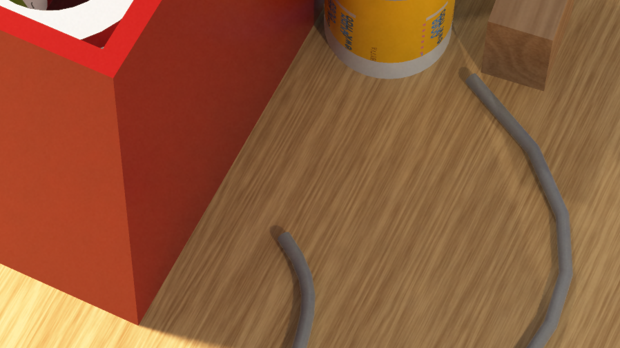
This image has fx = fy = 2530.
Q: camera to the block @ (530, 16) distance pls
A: I'd estimate 1219 millimetres.
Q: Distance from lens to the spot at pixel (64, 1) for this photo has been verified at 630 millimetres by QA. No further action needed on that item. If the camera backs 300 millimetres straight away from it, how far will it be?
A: It works out to 930 millimetres.
